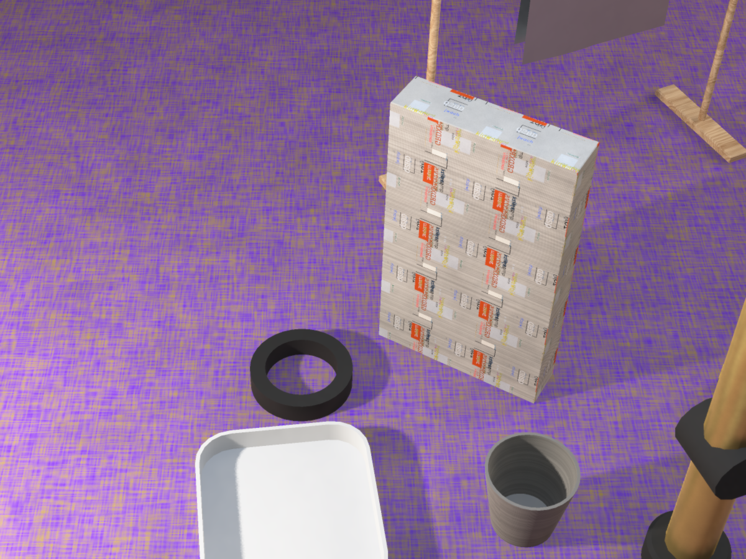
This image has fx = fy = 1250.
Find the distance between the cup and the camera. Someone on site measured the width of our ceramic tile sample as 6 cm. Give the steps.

Actual size: about 8.6 cm
Edges: (487, 494), (578, 483)
Size in pixels = sqrt((578 - 487)^2 + (494 - 483)^2) = 92 px
Depth = focal length * actual size / size in pixels = 1250 * 8.6 / 92 = 116.8 cm
